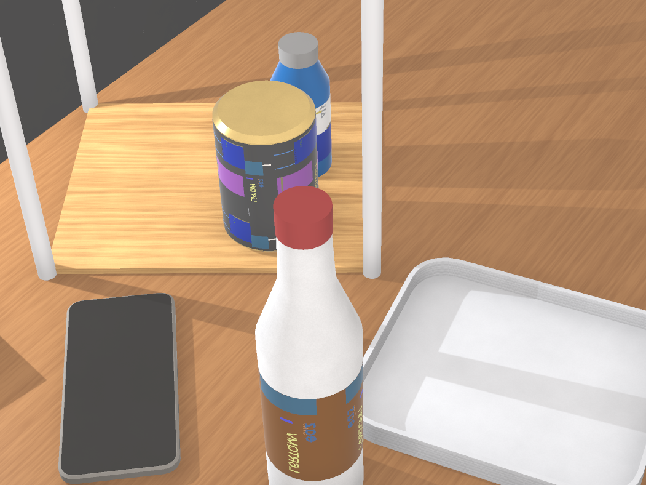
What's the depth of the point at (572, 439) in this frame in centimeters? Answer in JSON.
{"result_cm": 79.3}
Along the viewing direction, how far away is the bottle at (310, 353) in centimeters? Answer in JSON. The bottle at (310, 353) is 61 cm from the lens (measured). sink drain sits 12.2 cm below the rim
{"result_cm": 61}
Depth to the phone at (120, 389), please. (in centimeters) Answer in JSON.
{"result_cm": 76.6}
